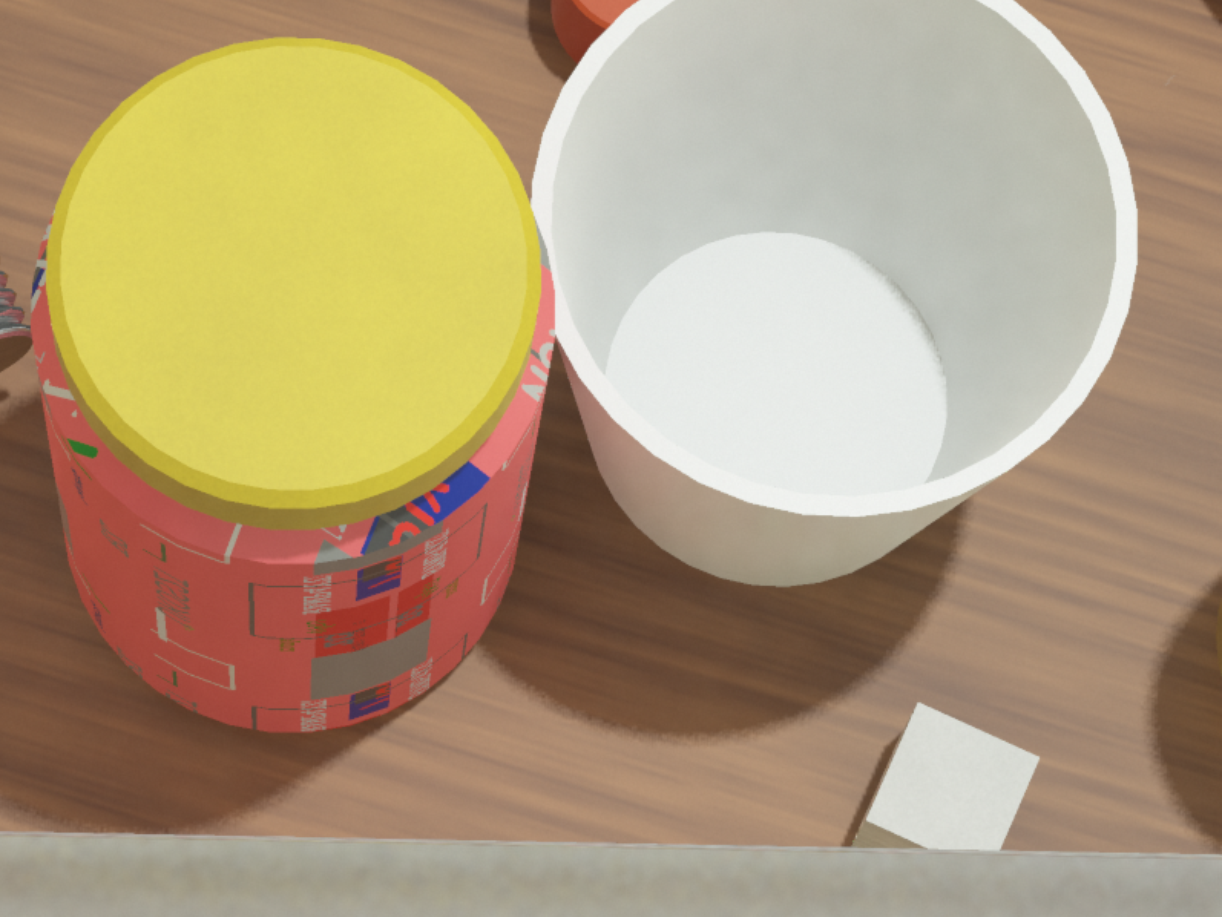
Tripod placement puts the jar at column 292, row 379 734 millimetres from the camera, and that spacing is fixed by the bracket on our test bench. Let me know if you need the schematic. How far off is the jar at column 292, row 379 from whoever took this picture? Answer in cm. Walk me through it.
Depth ≈ 73.4 cm (as stated)
There's nothing to calculate: the depth is 73.4 cm.
